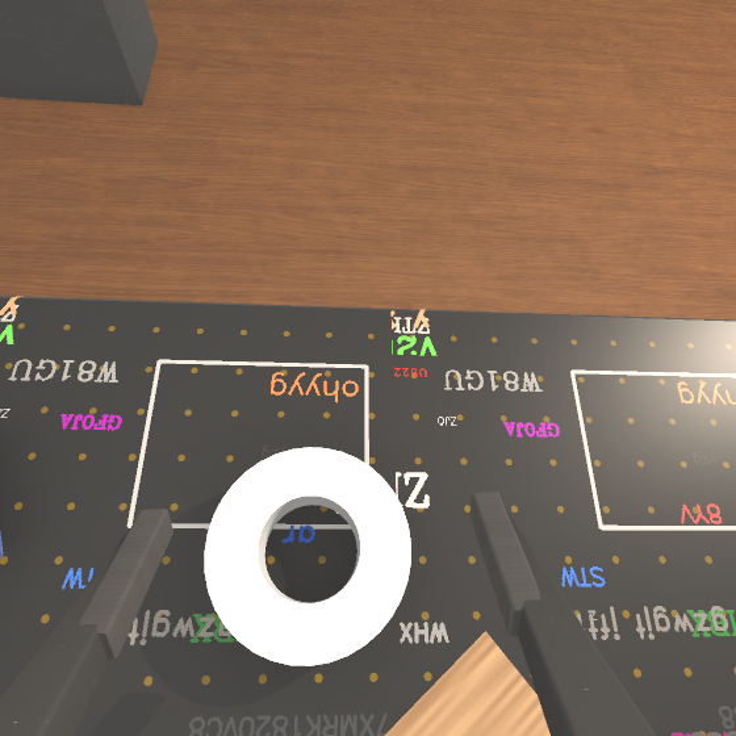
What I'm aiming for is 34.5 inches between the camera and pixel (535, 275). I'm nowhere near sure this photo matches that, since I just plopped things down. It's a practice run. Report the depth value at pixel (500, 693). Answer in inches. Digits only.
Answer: 6.4
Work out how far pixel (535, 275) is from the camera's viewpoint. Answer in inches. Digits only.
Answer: 46.2
